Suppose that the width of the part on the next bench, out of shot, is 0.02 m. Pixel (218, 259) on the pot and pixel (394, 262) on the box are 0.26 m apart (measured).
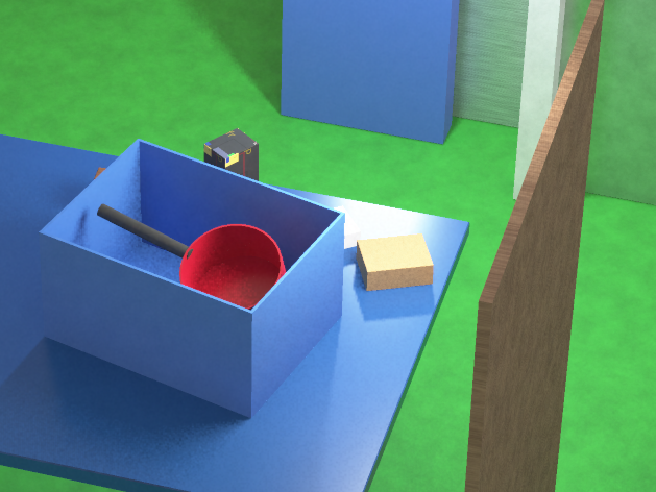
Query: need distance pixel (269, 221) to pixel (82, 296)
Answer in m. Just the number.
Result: 0.28
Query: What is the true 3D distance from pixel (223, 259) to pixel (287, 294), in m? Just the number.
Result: 0.18
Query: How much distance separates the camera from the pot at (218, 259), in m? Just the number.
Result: 3.76
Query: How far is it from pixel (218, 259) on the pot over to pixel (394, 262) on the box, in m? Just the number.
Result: 0.26
